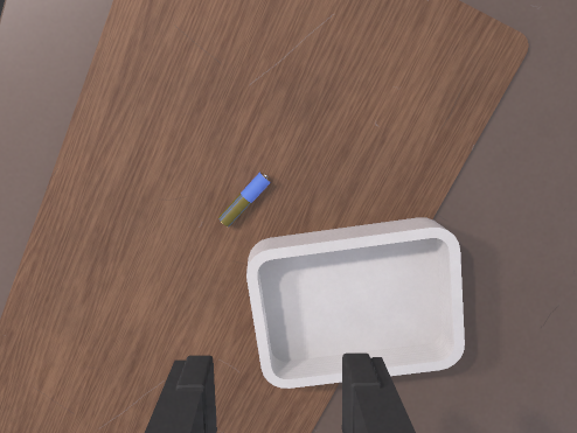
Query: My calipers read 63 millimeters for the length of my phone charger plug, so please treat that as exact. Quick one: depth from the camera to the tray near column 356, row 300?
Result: 377 millimeters
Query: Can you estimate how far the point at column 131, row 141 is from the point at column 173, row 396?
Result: 259 millimeters
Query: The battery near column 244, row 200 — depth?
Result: 350 millimeters
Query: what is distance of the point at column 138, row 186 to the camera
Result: 355 millimeters
